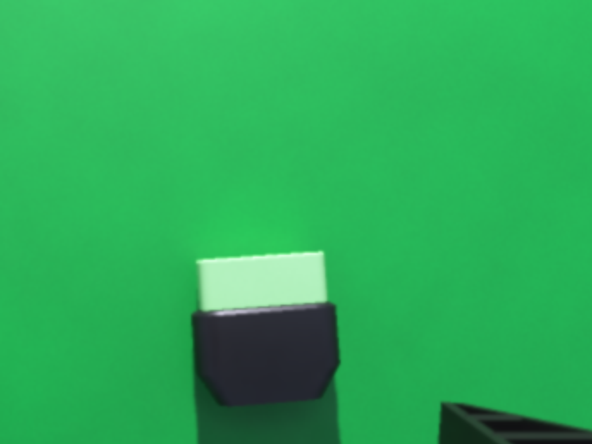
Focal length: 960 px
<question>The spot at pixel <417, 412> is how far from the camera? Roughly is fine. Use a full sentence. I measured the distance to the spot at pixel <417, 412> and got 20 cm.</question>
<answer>The z-distance from the camera to the spot at pixel <417, 412> is 20 cm.</answer>
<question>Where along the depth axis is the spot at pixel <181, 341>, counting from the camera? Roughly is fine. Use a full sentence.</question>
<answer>The depth at the spot at pixel <181, 341> is 19 cm.</answer>
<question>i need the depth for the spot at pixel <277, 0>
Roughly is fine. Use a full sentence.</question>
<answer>In camera coordinates, the spot at pixel <277, 0> has a depth of 20 cm.</answer>
